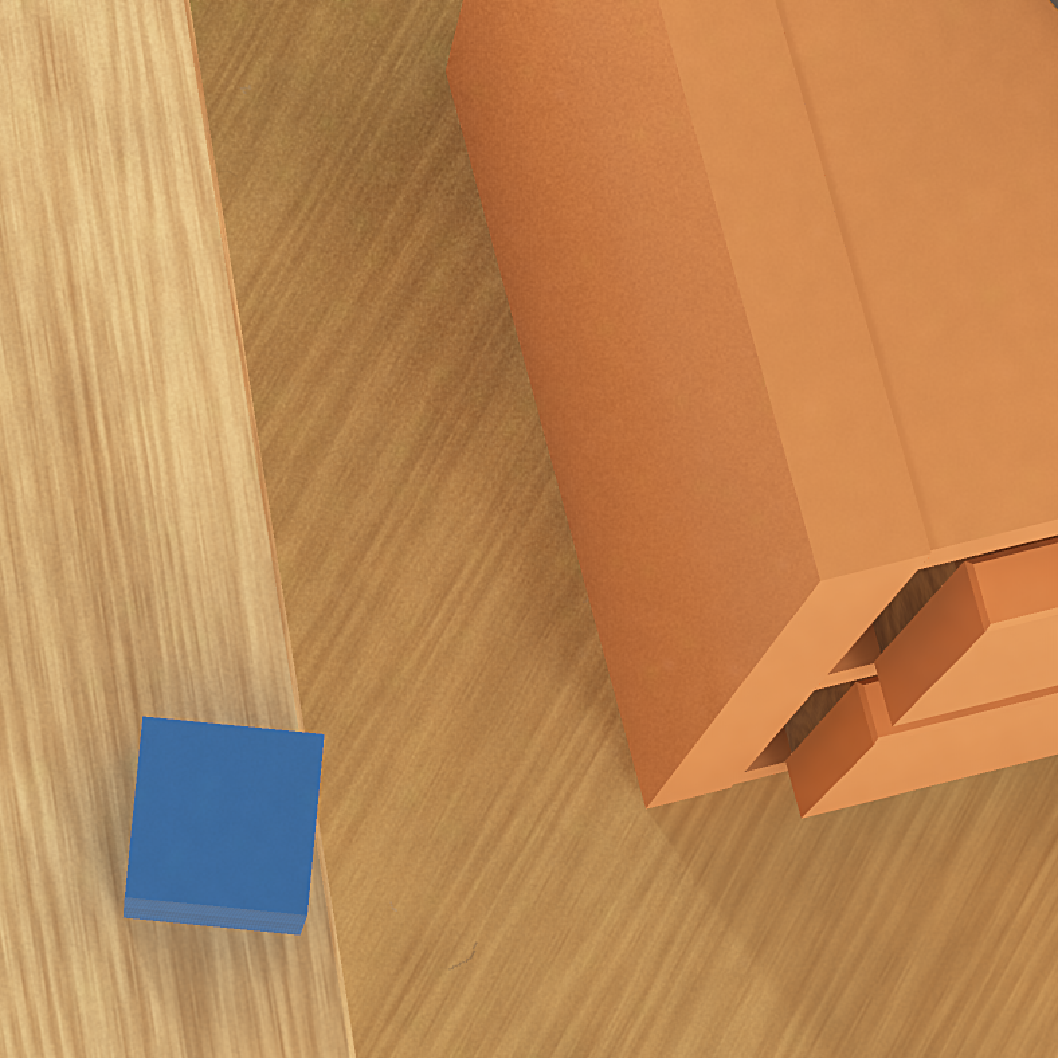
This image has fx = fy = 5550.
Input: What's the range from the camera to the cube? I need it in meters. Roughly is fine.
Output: 0.9 metres
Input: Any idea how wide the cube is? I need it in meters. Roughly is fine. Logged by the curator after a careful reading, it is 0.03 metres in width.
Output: 0.03 metres
